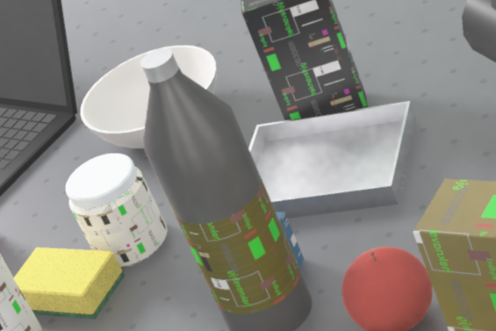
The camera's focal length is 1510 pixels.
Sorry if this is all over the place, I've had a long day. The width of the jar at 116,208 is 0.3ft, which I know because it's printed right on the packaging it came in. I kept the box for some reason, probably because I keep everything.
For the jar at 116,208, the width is 0.3ft.
